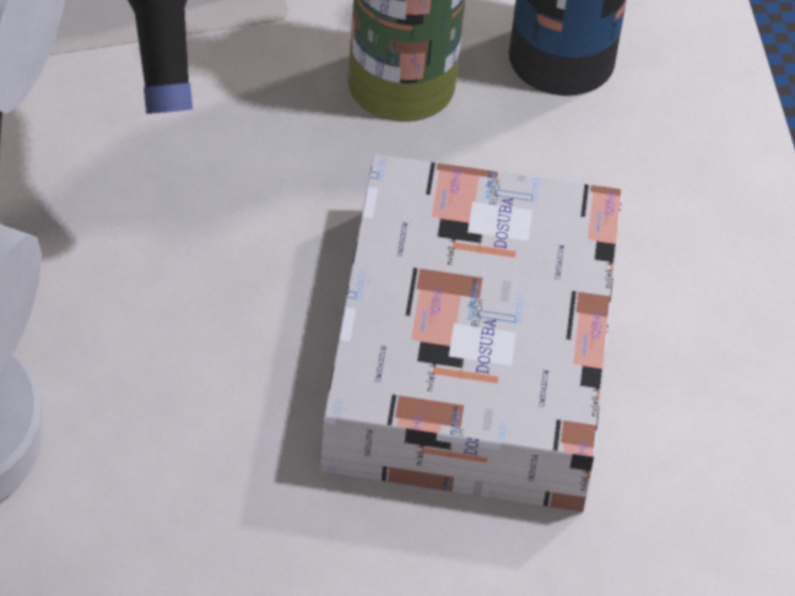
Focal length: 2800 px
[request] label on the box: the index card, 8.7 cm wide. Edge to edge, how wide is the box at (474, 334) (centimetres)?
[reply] 16
